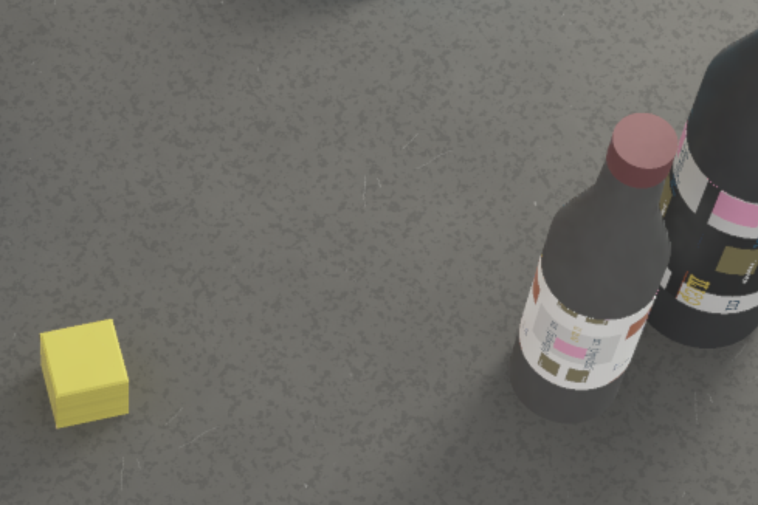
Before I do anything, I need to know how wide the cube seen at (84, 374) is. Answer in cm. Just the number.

4

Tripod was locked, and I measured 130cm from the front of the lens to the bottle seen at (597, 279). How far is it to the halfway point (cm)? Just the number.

65

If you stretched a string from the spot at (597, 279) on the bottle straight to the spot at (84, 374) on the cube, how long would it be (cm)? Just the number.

29

